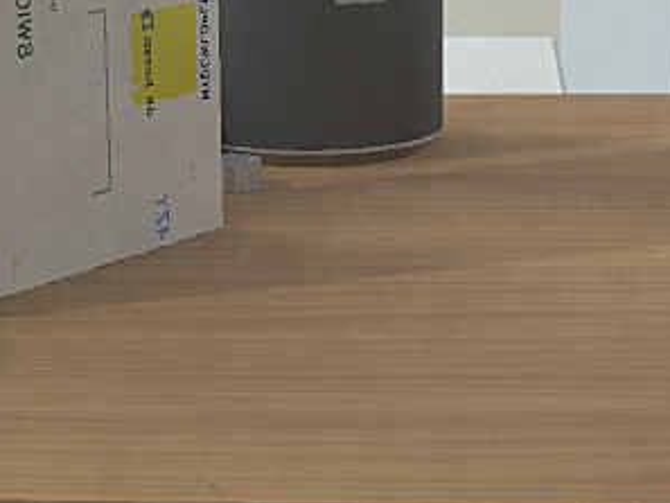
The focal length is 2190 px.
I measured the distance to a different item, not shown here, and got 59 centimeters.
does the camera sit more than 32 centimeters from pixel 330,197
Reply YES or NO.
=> YES.
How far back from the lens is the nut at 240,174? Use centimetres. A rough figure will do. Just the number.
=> 51
